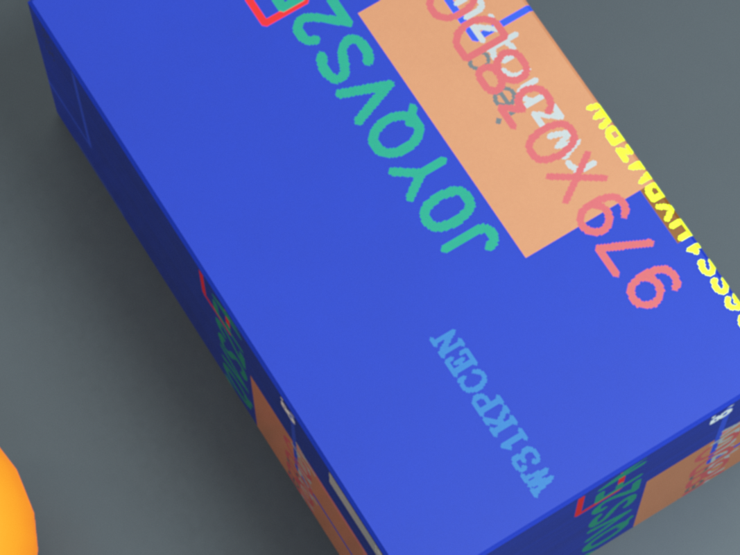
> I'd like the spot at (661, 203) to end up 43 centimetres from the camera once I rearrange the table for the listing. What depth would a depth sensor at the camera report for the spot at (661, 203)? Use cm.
roughly 61 centimetres
